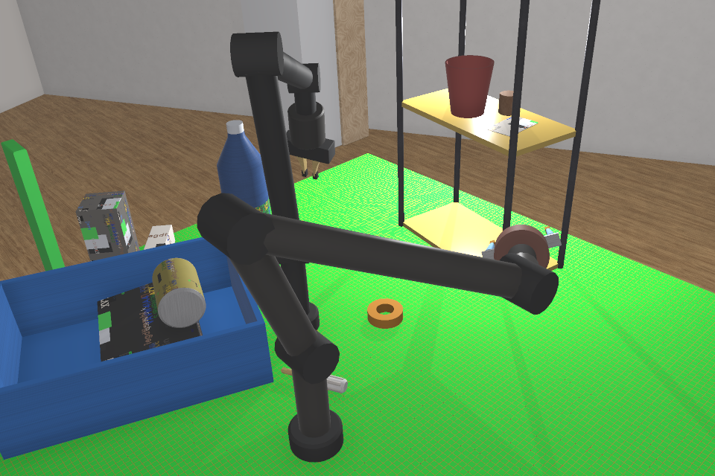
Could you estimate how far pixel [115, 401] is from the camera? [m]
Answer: 0.968
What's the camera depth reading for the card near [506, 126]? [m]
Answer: 1.181
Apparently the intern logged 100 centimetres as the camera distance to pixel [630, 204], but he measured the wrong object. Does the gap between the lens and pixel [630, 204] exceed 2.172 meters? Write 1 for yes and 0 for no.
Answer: 1
